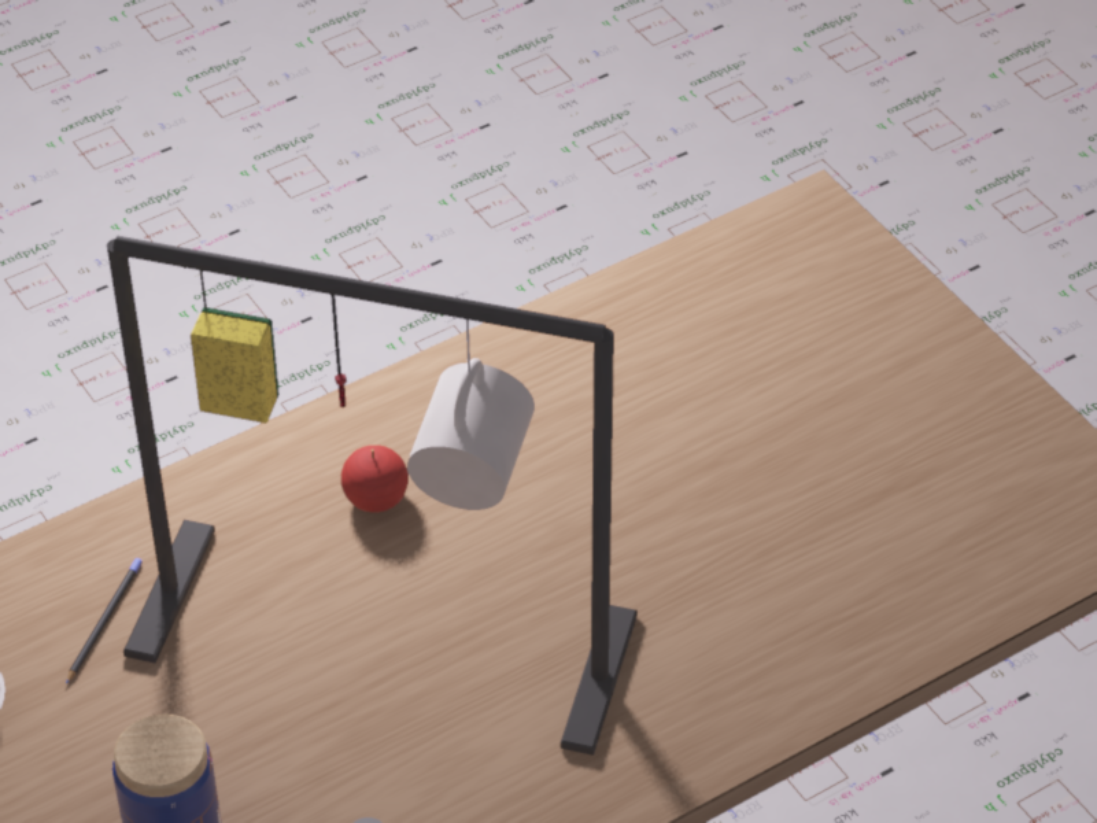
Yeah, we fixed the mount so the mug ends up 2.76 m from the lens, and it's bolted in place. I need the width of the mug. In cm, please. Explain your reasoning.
Distance = 276.0 cm (from the question)
Opposite edges: (425, 418), (519, 453)
Span in the image = sqrt((519 - 425)^2 + (453 - 418)^2) = 100 px
Focal length ≈ 2920 px
True span = distance * span in the image / focal length = 276.0 * 100 / 2920 = 9.5 cm
